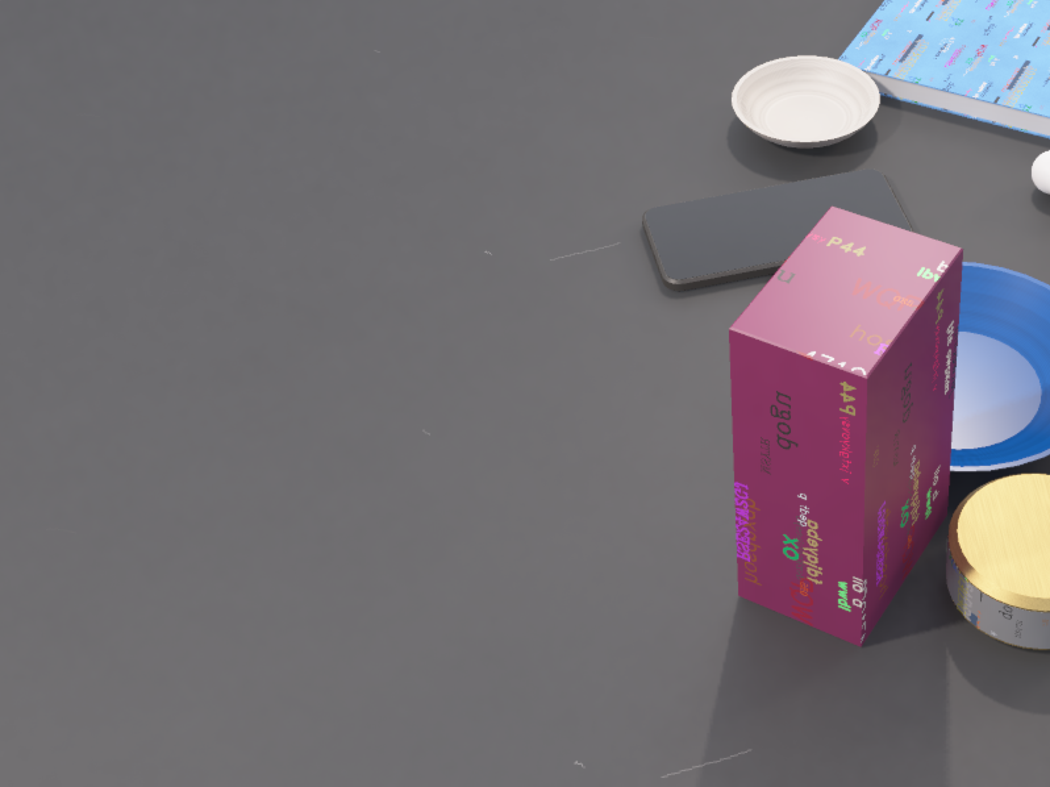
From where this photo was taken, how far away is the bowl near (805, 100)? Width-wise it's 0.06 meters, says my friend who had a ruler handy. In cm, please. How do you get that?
Physical size = 6.0 cm (as stated)
Edge pixels: (732, 97), (876, 106)
Apparent size = √((876 − 732)² + (106 − 97)²) = 144 px
Focal length ≈ 2040 px
Depth = focal length × physical size / apparent size = 2040 × 6.0 / 144 = 85.0 cm
